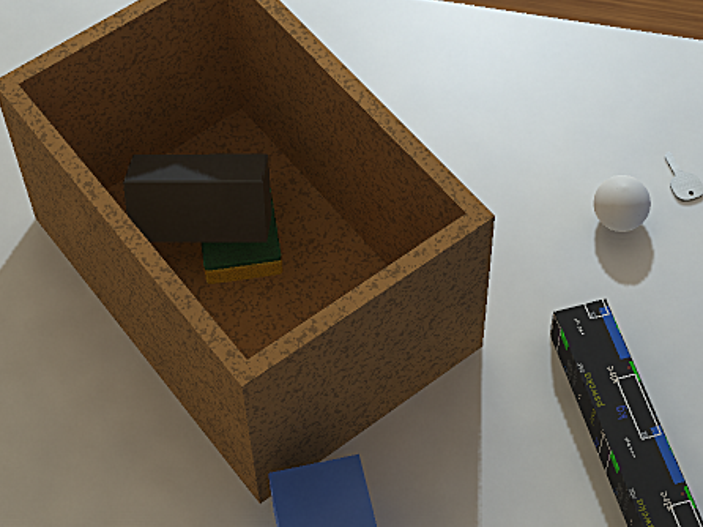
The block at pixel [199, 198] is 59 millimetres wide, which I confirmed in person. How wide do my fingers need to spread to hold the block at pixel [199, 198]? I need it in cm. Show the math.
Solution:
Actual span = 5.9 cm (from the question)
No estimate is needed, so the answer is 5.9 cm.
